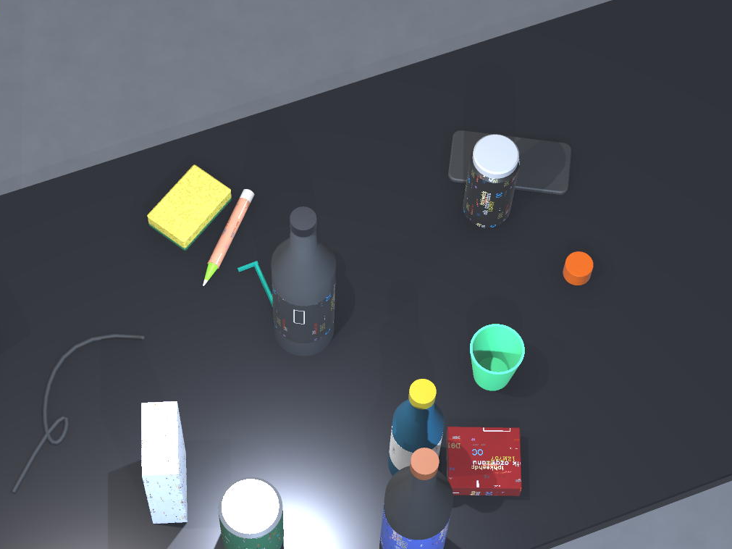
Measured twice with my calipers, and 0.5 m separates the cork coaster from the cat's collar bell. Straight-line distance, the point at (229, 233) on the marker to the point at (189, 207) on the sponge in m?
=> 0.06
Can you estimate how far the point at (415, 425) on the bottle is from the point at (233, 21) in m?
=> 1.41
